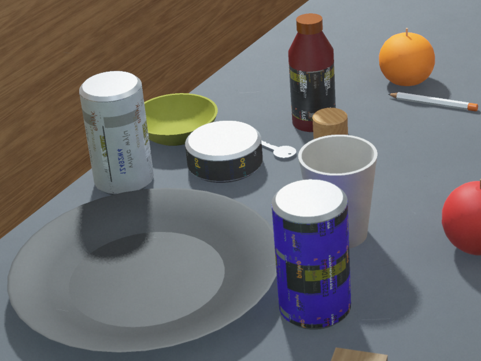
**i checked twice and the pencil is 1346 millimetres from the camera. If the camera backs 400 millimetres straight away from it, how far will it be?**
1746 millimetres

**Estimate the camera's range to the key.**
1270 millimetres

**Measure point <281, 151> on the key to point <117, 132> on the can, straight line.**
200 millimetres

